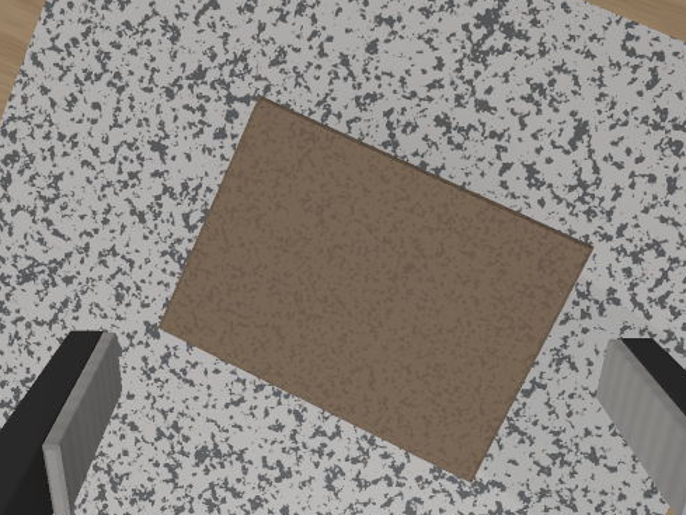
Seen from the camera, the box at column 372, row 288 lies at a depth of 13.3 centimeters.
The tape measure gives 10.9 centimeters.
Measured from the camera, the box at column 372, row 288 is 10.9 centimeters away.
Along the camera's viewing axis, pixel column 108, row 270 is 19.6 centimeters out.
